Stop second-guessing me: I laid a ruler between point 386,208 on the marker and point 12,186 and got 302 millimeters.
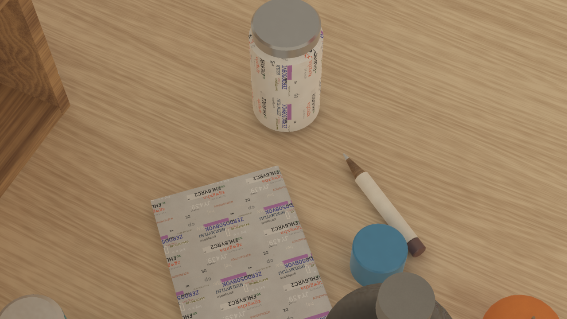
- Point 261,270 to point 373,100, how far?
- Straight line: 191 millimeters.
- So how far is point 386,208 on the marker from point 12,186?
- It comes to 302 millimeters.
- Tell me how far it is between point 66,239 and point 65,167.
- It comes to 68 millimeters.
